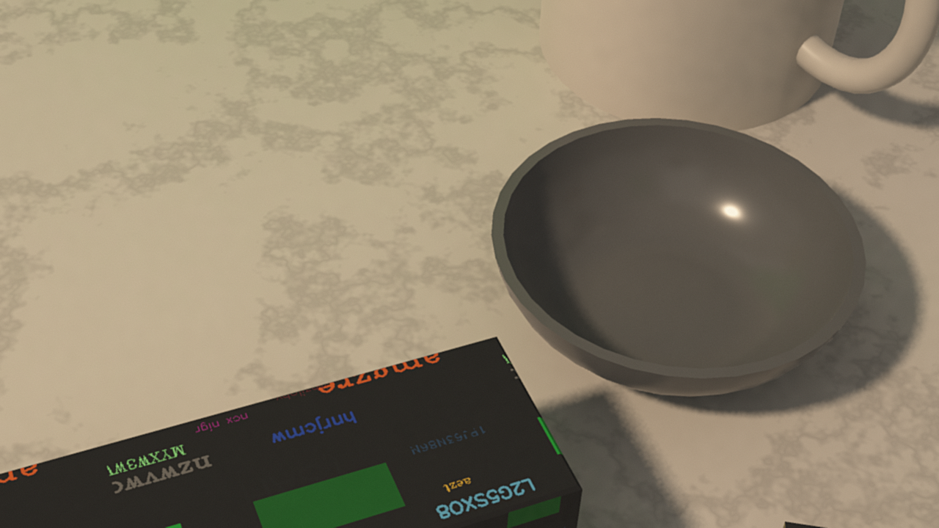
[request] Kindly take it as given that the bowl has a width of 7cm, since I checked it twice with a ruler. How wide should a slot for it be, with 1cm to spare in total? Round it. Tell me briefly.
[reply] It works out to 8cm.
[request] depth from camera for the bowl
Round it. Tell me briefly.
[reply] In camera coordinates, the bowl has a depth of 32cm.
